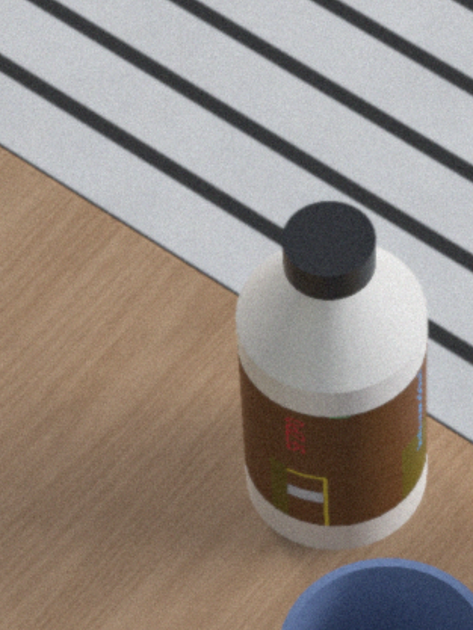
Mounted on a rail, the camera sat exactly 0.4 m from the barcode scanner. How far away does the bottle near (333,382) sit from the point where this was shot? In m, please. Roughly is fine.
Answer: 1.3
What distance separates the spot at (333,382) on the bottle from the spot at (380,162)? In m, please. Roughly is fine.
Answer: 1.1
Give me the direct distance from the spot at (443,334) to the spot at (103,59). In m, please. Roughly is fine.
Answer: 0.3
